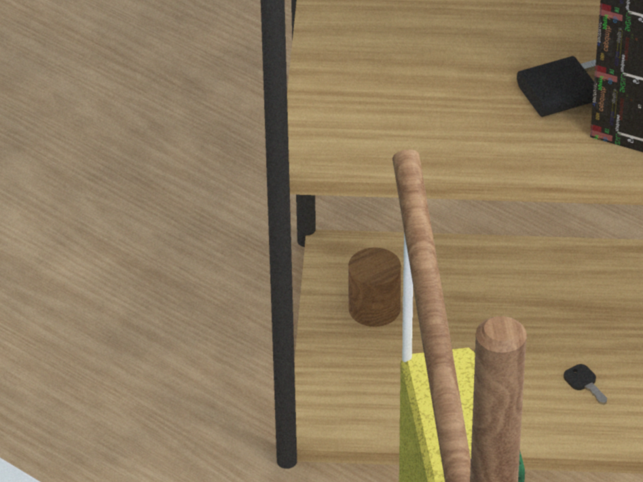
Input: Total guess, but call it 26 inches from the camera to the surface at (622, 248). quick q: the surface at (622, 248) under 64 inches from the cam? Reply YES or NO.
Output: NO
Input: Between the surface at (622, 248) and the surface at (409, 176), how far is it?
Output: Roughly 59 inches.
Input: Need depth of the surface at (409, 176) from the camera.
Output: The surface at (409, 176) sits about 32 inches away.
